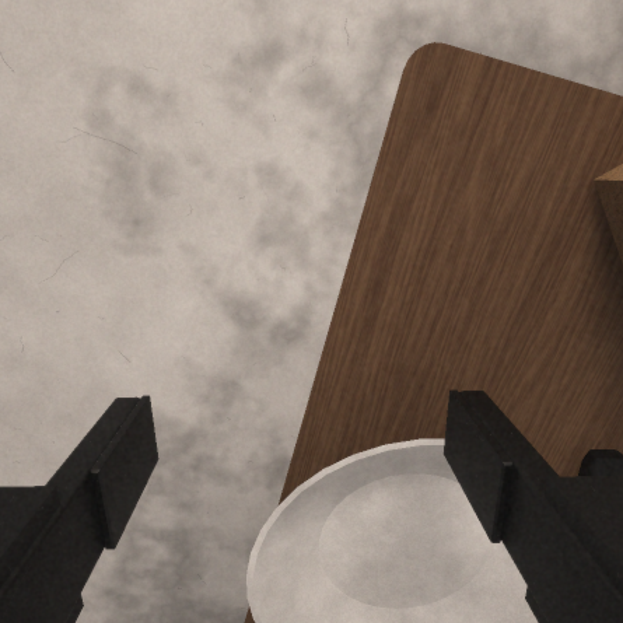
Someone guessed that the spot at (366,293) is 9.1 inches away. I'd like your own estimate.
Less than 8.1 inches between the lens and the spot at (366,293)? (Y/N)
Y
